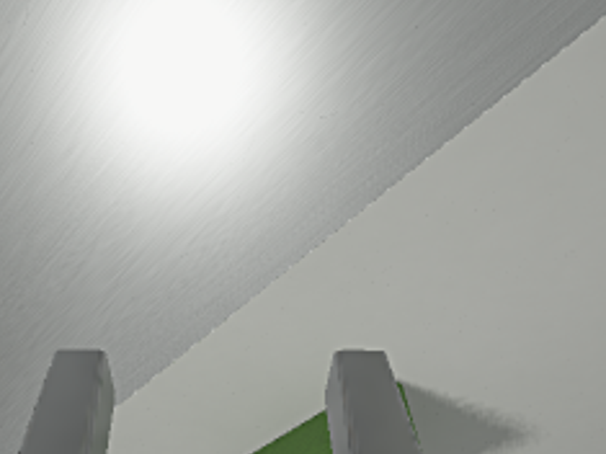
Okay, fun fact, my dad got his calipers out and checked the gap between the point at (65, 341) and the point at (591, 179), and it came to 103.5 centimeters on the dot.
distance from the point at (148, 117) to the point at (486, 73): 17.8 centimeters
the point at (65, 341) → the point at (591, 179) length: 103.5 centimeters
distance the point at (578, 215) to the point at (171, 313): 102.5 centimeters
